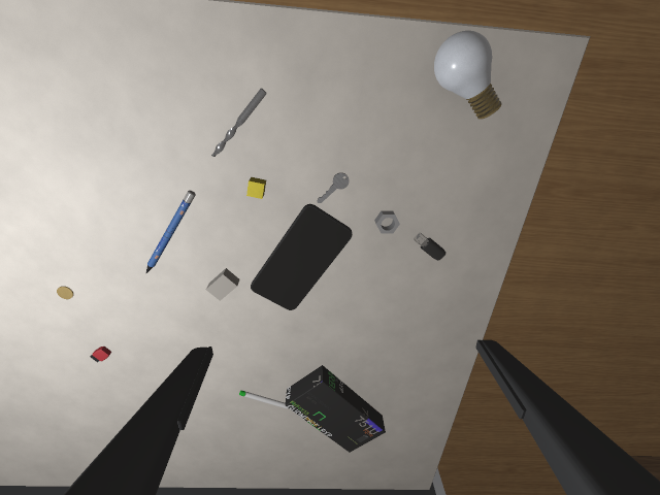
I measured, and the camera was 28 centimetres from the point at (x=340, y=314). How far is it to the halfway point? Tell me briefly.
That comes to 14 centimetres.

